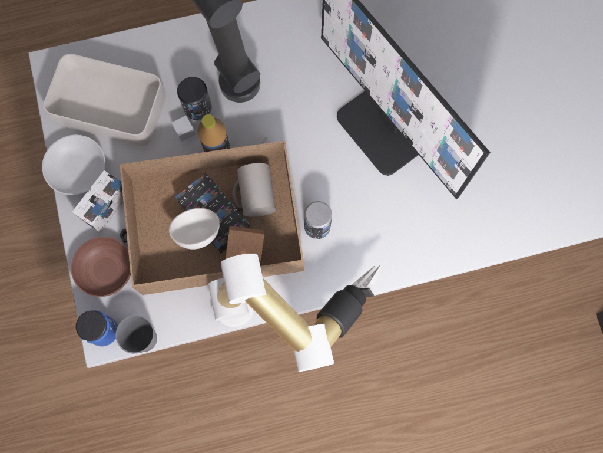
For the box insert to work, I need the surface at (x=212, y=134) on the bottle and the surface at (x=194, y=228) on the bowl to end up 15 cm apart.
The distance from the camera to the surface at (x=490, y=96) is 204 cm.
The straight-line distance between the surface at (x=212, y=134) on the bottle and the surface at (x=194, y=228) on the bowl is 23 cm.
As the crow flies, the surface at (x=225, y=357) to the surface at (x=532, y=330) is 102 cm.
